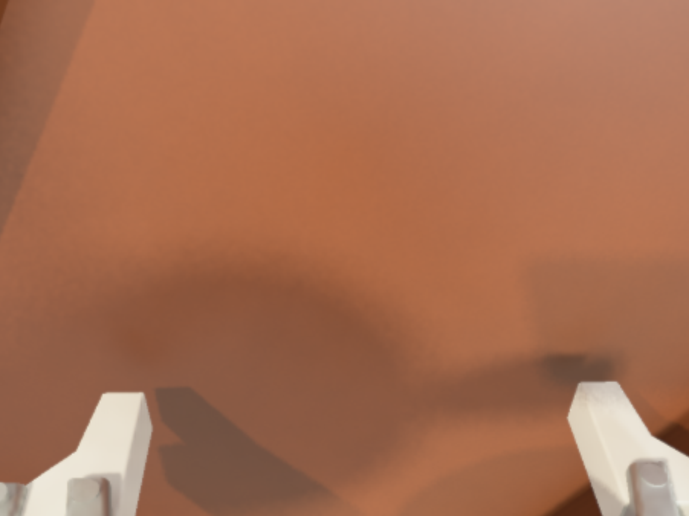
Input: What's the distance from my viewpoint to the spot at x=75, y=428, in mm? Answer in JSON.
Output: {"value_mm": 163}
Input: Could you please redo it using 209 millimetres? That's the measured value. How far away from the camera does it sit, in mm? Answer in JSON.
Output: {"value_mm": 209}
